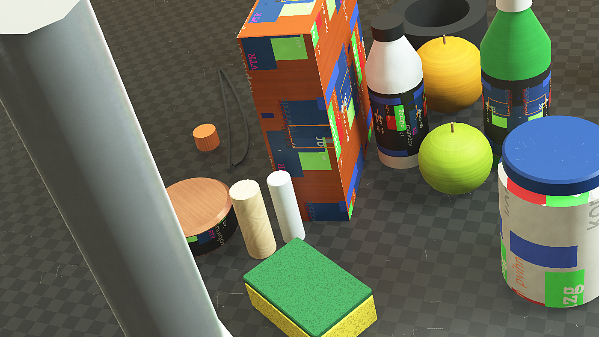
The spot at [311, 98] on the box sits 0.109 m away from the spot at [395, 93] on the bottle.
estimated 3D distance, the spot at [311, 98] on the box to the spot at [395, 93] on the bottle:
0.109 m
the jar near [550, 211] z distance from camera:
0.545 m
